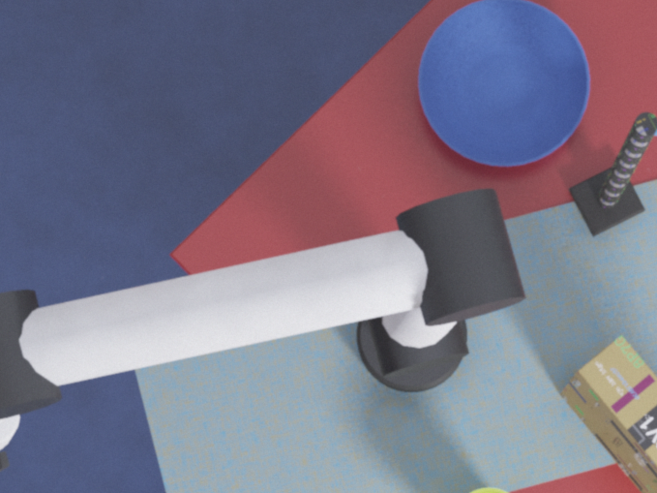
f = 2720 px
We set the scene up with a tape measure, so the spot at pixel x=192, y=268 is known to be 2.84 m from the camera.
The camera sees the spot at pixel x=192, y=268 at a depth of 2.84 m.
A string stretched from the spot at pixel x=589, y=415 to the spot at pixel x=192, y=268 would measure 0.45 m.
